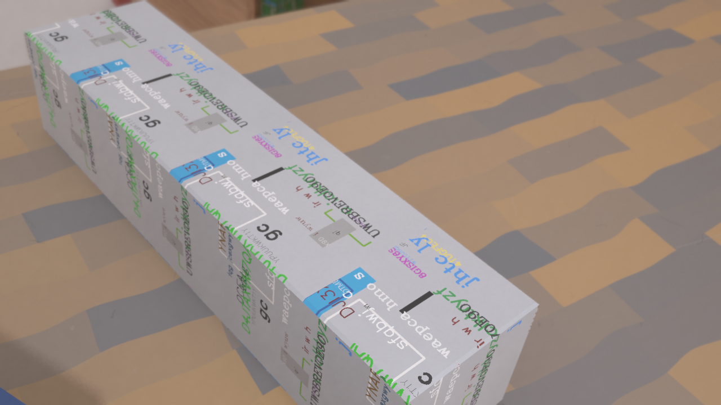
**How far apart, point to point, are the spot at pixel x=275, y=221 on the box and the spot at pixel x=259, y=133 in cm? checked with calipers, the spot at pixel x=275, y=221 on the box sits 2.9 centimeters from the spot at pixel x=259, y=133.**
2.9

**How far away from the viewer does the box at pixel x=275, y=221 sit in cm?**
14.6

